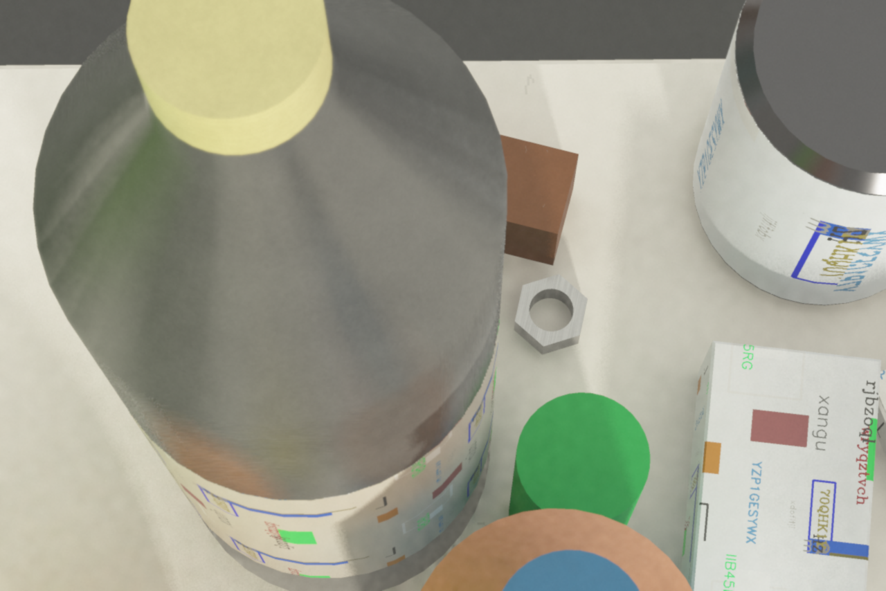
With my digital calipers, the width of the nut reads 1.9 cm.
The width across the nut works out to 1.9 cm.
